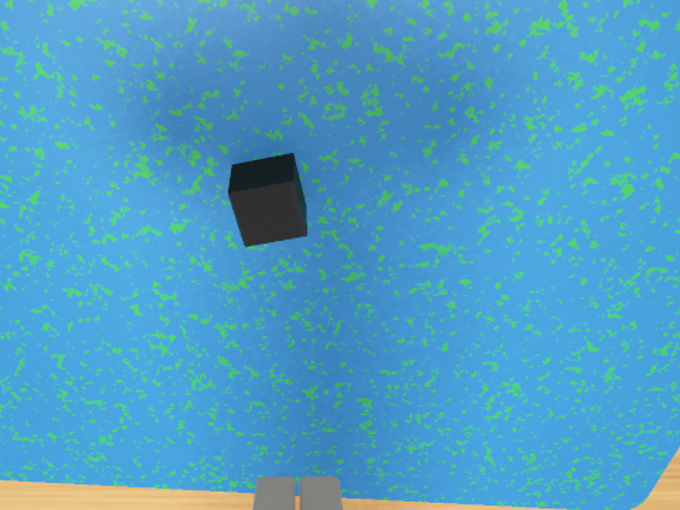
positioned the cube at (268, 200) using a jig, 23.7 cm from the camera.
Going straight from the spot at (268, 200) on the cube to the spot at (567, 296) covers 14.1 cm.
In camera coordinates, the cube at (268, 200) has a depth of 23.7 cm.
